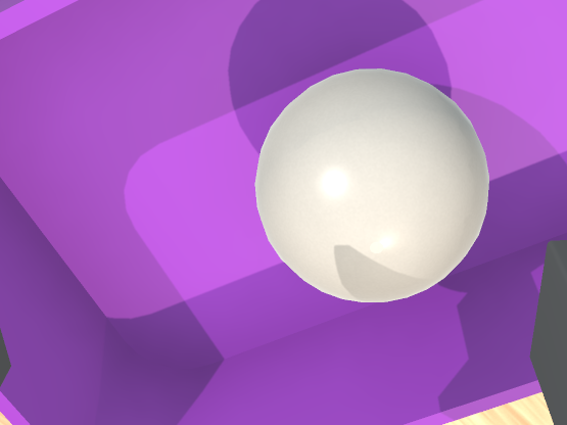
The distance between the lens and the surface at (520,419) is 12 in.
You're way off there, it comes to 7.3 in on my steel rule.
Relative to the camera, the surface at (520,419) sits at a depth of 7.3 in.
